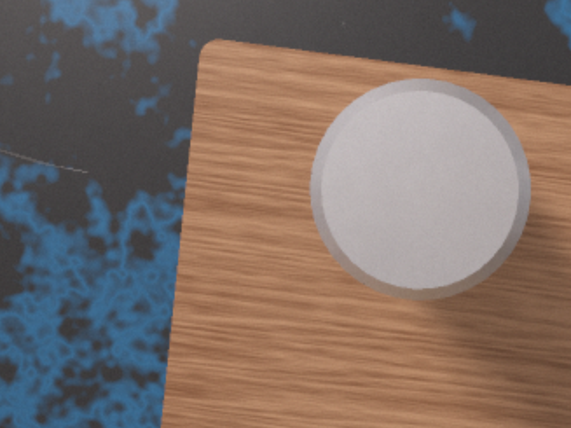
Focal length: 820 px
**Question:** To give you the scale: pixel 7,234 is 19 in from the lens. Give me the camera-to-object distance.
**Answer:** 19 in

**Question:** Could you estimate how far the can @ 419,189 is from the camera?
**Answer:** 11.4 in

